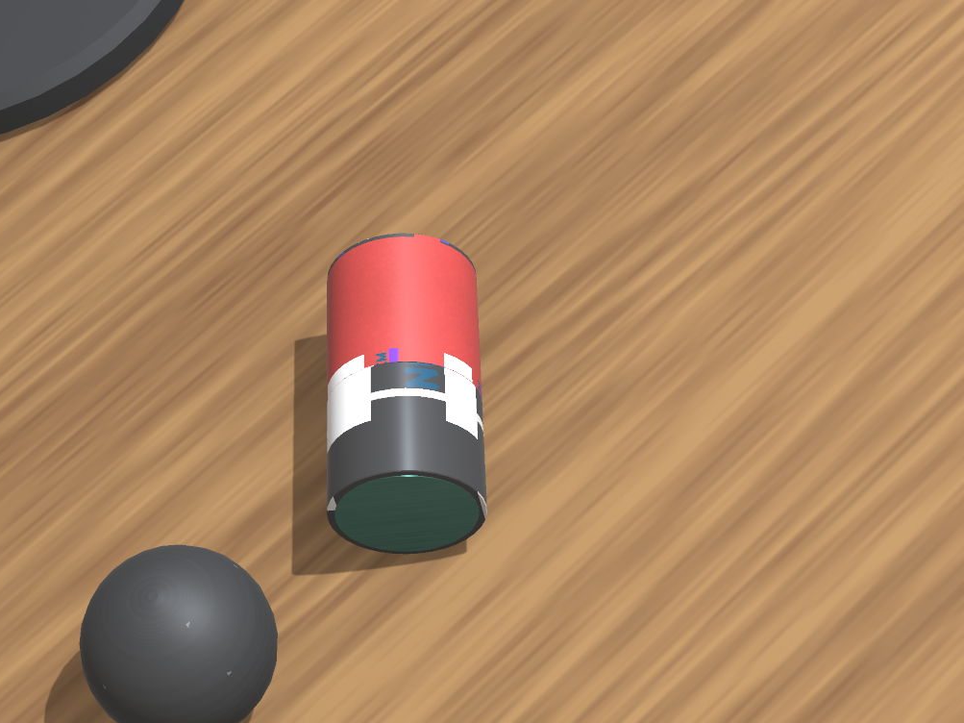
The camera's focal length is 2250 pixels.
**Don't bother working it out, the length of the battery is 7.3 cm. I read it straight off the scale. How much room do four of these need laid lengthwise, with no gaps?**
29.2 cm.

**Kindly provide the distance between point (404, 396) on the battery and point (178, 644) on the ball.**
Approximately 7.5 cm.

